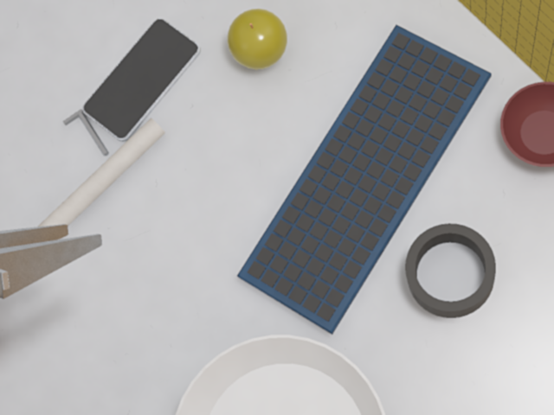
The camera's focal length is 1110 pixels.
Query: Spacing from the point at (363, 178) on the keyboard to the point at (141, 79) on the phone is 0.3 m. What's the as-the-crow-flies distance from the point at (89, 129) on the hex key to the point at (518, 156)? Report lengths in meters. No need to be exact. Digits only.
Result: 0.5
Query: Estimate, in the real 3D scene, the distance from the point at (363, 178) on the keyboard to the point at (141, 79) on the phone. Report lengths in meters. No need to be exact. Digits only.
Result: 0.3
